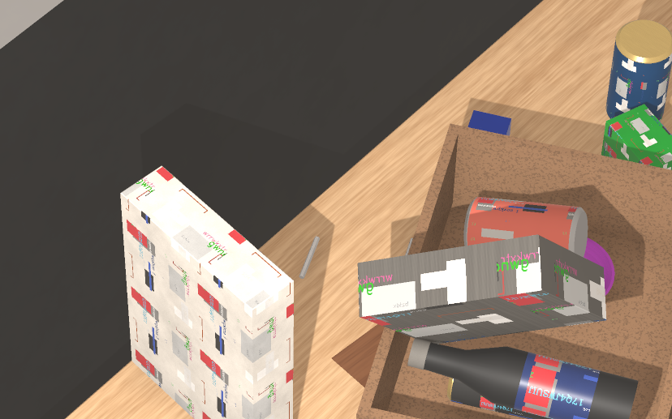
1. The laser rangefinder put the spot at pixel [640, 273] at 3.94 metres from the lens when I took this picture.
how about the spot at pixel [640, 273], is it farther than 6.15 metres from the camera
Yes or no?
No
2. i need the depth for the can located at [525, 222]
3.85 metres
